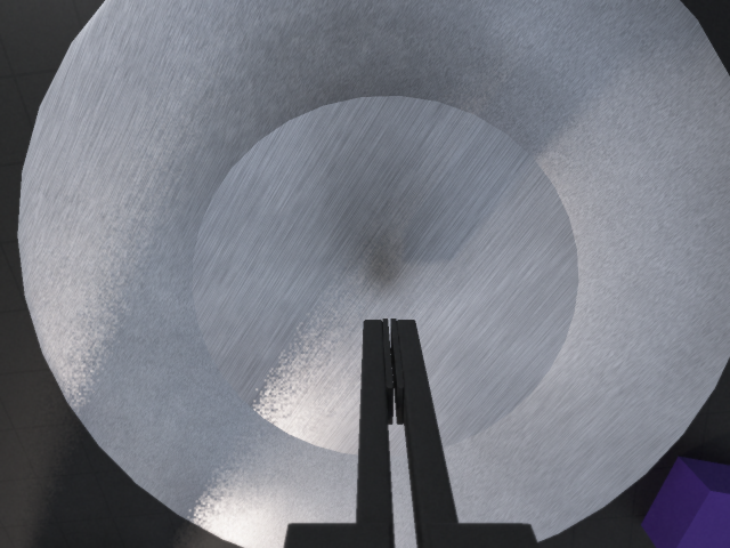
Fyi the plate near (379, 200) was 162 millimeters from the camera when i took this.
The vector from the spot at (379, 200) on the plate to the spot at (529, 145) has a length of 57 millimeters.
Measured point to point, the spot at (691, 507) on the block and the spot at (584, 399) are 73 millimeters apart.
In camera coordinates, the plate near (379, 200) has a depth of 162 millimeters.
